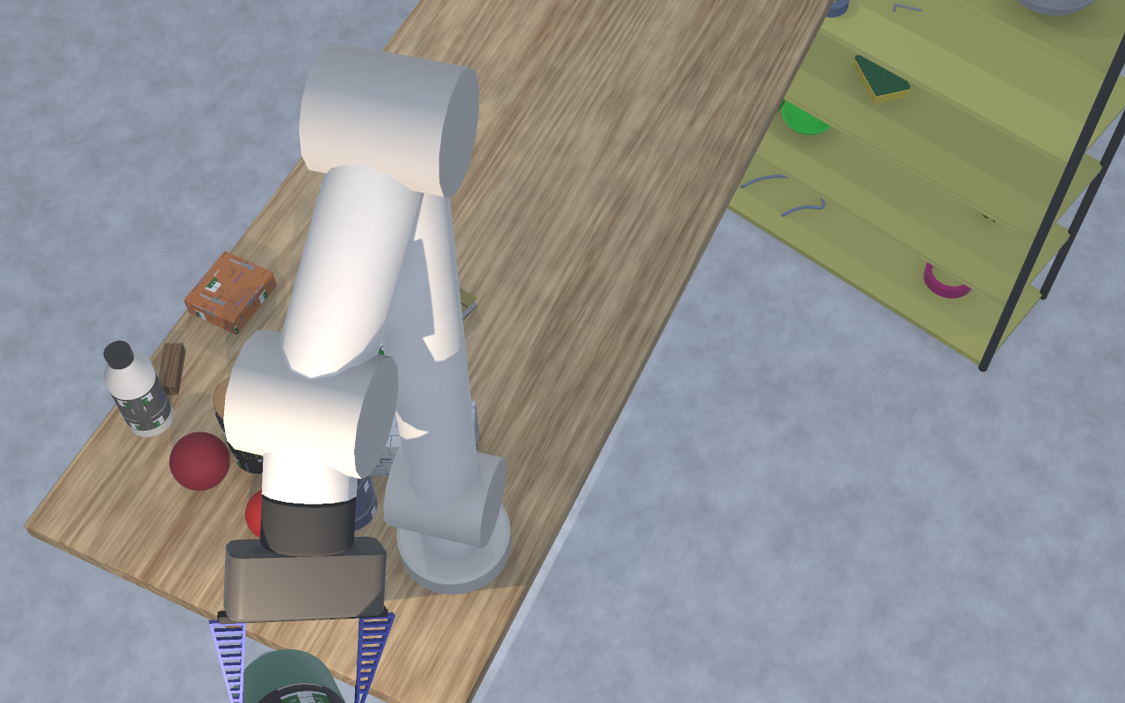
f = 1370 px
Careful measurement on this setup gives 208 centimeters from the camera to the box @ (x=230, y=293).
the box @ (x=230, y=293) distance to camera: 208 centimeters
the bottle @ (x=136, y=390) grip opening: 7 centimeters
